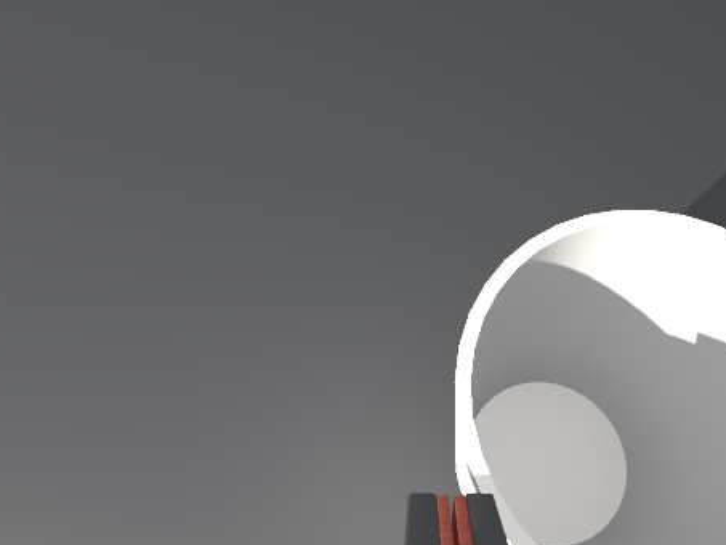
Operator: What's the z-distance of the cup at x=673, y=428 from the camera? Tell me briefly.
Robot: Roughly 164 millimetres.
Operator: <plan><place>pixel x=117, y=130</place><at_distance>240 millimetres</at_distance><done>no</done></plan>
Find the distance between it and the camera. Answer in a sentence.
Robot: Its depth is about 248 millimetres.
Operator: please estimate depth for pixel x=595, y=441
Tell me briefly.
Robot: Approximately 189 millimetres.
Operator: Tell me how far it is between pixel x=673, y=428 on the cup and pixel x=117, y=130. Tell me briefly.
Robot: Around 228 millimetres, point to point.
